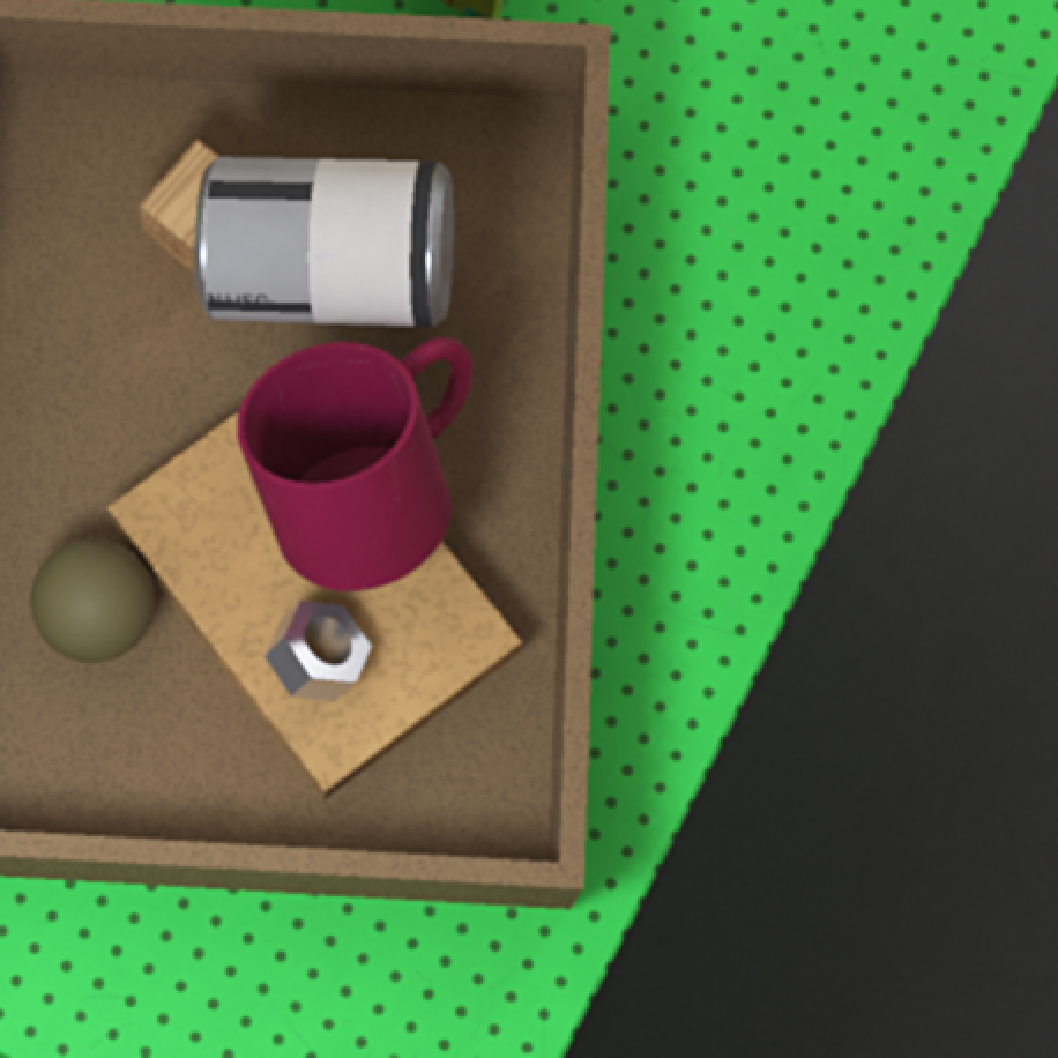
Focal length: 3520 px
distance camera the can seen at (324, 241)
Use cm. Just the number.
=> 156
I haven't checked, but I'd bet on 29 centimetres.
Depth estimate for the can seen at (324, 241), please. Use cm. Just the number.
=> 156
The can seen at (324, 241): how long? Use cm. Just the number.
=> 11
